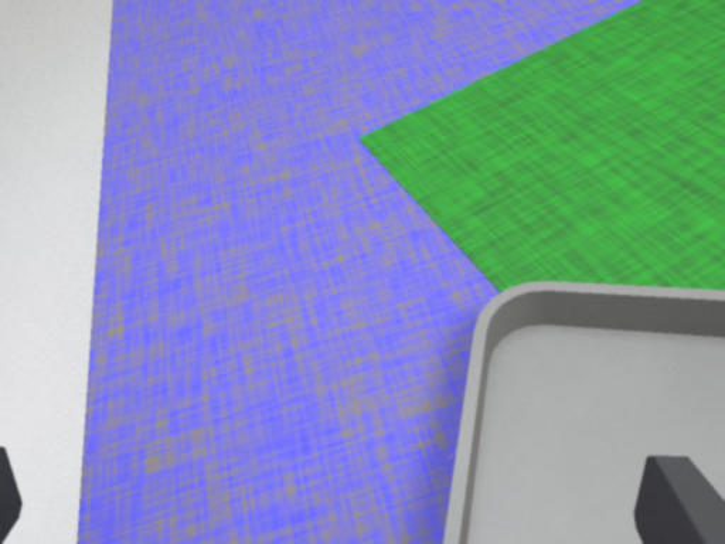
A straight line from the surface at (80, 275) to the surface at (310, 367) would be 1341 mm long.
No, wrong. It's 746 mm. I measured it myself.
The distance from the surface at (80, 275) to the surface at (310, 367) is 746 mm.
